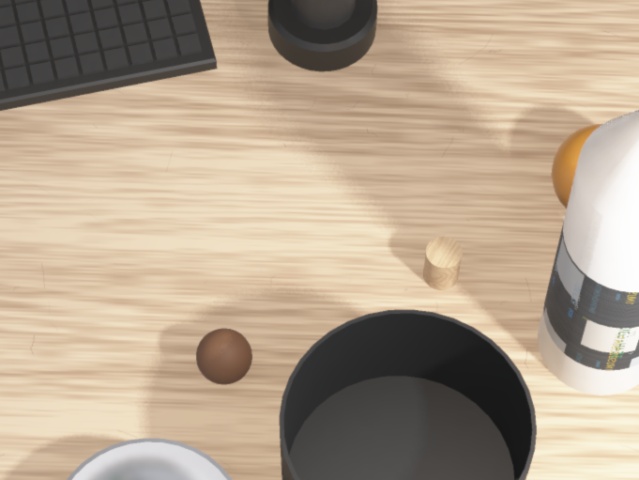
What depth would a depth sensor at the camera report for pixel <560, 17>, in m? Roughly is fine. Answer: approximately 1.7 m
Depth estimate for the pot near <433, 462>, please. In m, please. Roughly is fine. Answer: approximately 1.5 m
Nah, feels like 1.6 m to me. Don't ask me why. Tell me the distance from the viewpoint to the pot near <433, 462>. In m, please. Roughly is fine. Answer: approximately 1.5 m
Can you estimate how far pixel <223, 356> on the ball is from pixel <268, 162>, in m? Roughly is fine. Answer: approximately 0.2 m
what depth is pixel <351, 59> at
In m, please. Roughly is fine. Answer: approximately 1.7 m
